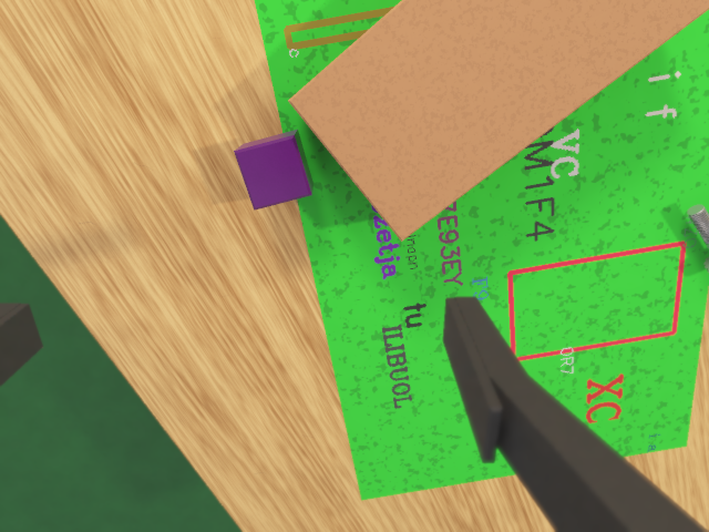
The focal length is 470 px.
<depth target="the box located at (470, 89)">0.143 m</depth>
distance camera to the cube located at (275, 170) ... 0.16 m
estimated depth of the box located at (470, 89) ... 0.143 m
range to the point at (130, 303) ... 0.199 m
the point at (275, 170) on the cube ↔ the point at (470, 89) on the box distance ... 0.068 m
